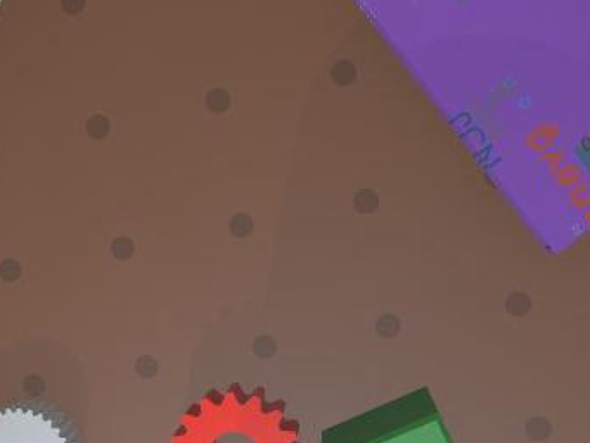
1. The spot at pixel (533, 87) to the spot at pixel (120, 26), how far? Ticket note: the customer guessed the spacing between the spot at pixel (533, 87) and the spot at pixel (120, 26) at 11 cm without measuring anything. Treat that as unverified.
12.5 cm
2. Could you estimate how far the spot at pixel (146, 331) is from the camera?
26 cm
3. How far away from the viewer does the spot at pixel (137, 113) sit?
25.9 cm
